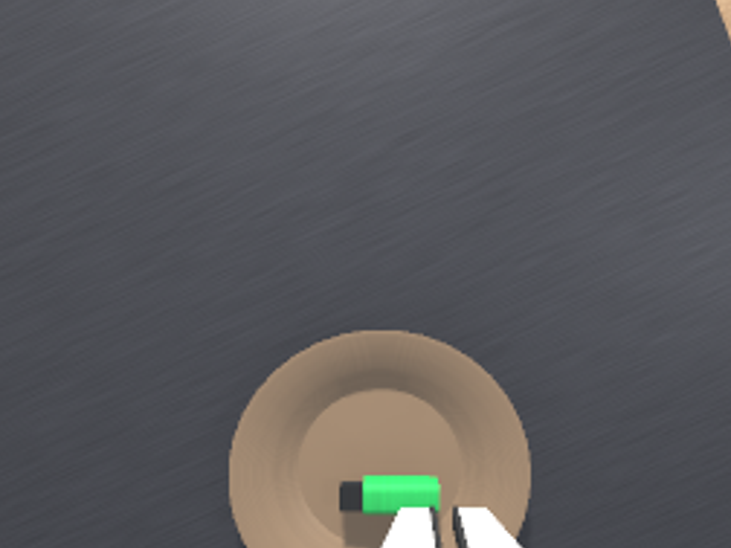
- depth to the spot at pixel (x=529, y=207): 32 centimetres
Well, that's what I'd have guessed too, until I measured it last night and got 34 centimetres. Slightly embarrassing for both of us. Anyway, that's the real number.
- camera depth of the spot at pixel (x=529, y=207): 34 centimetres
